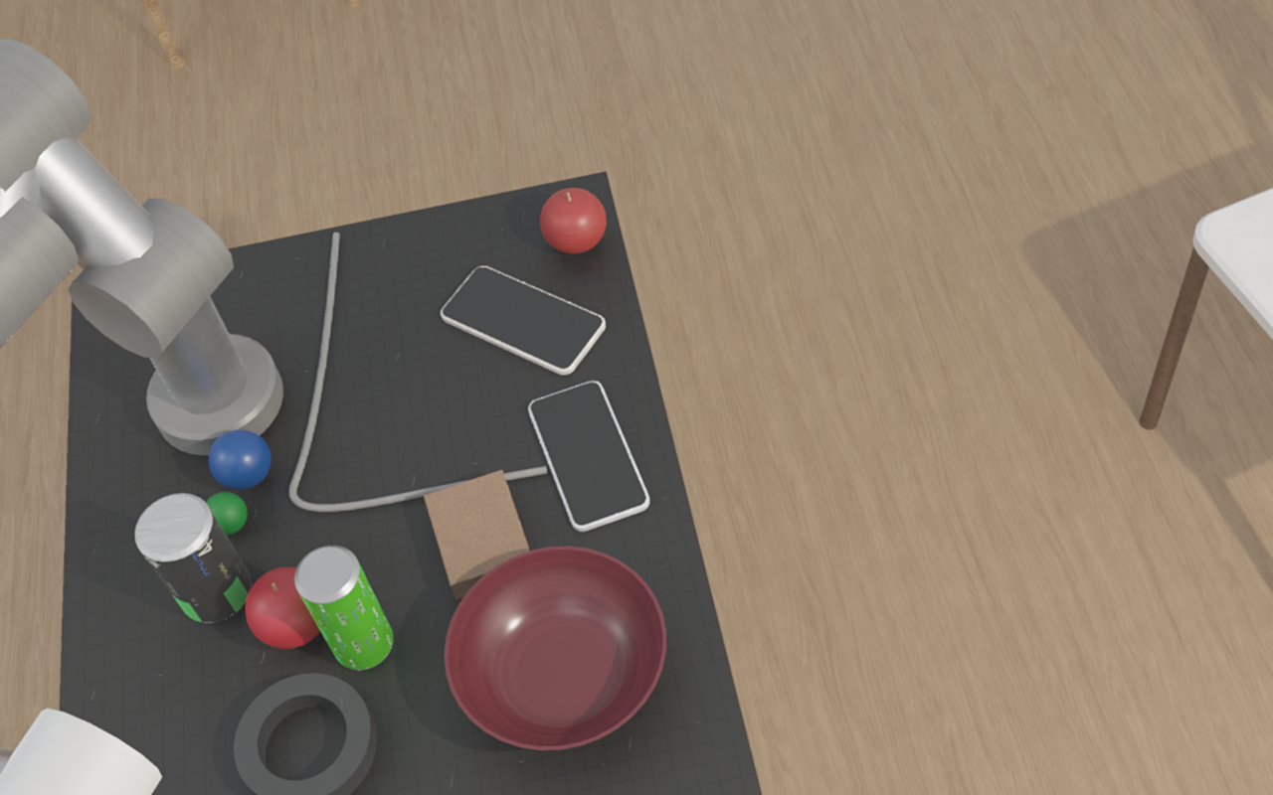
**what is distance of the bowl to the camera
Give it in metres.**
1.34

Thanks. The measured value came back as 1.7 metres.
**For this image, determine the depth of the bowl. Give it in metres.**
1.7

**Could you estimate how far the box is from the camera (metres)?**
1.76

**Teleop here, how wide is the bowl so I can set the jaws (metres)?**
0.24

